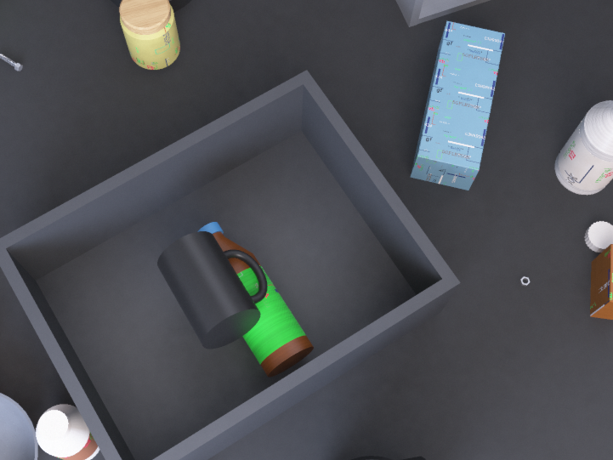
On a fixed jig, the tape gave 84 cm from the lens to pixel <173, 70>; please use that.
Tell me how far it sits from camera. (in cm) 84
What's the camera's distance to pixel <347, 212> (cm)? 79.1
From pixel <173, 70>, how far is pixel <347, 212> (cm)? 22.2
